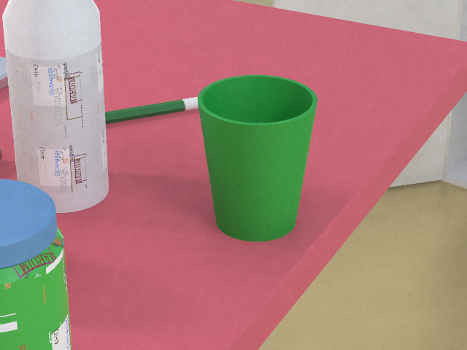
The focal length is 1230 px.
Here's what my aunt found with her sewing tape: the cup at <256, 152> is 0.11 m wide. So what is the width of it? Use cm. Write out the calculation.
True size ≈ 11.0 cm, as given
There's nothing to calculate: the width is 11.0 cm.
